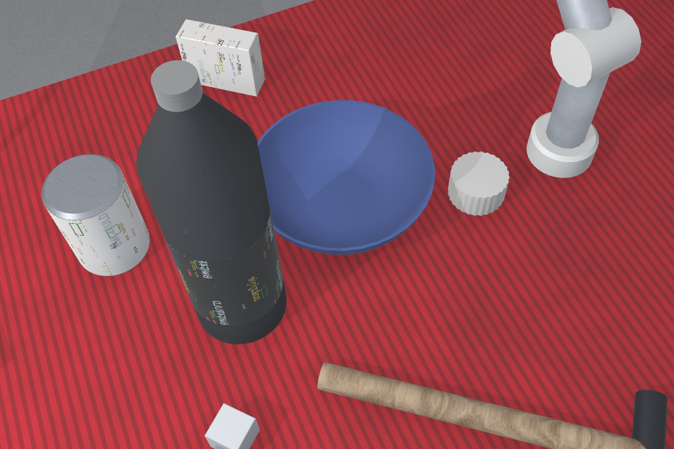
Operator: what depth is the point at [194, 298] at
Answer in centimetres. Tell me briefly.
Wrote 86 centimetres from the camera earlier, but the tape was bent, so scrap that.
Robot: It's about 66.3 centimeters away.
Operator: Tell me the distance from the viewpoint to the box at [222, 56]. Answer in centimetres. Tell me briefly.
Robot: 84.8 centimeters from the camera.
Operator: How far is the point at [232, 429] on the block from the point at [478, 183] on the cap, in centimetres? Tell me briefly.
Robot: approx 34.2 centimeters
